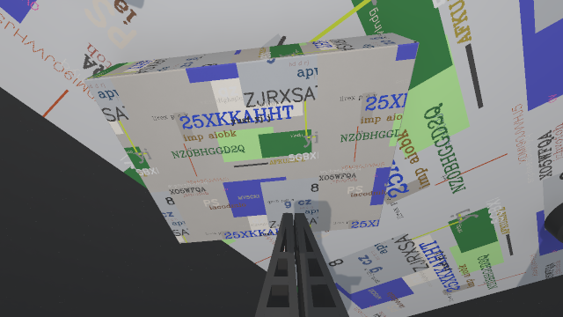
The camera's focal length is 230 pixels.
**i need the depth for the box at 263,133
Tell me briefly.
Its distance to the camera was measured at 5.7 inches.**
According to the information above, 5.7 inches.

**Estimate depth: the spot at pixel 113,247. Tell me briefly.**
54.8 inches.

